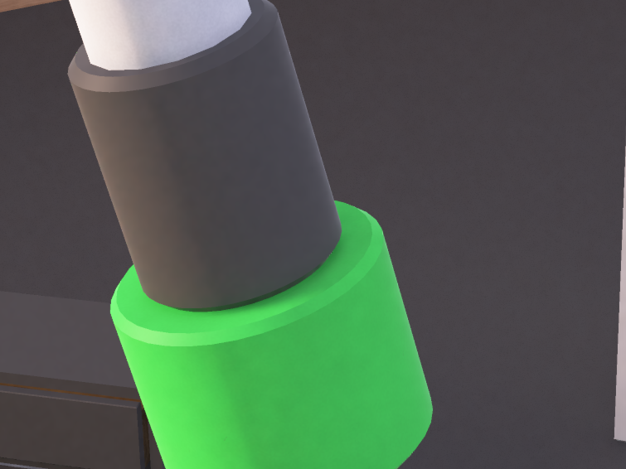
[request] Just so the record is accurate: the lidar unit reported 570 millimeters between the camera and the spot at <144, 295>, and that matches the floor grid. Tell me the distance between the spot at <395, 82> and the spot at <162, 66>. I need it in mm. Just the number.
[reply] 3026
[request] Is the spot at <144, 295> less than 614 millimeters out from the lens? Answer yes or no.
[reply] yes
